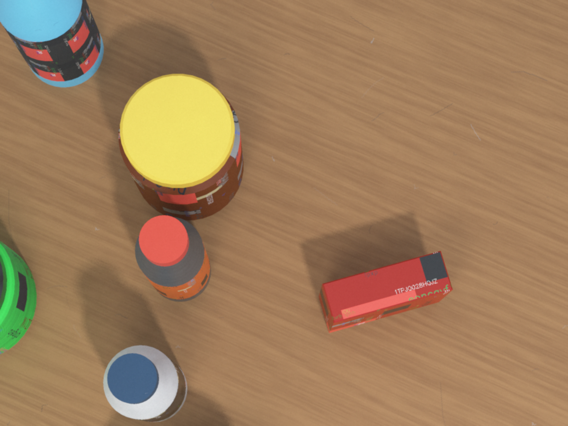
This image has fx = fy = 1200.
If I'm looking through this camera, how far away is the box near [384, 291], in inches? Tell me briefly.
I'd estimate 31.4 inches.
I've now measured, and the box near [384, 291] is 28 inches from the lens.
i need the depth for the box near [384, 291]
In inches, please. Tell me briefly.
It's 28 inches away.
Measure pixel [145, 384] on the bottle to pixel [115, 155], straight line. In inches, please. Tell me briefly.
Straight line: 8 inches.
